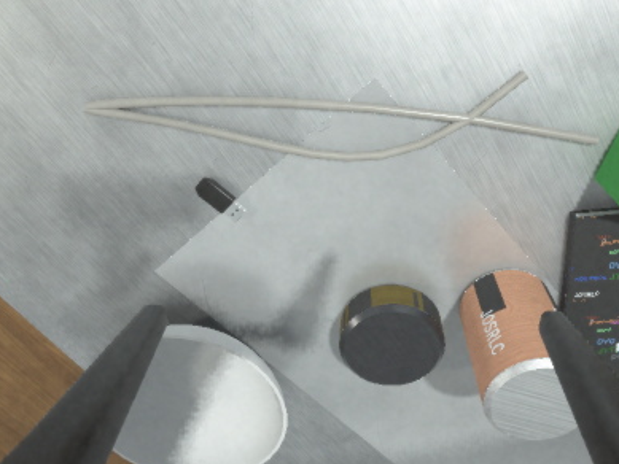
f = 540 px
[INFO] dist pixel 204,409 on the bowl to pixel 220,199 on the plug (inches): 8.9
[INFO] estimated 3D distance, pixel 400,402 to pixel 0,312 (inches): 53.7
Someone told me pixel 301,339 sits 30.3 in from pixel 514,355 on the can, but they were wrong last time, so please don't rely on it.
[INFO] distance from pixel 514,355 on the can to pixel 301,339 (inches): 7.6
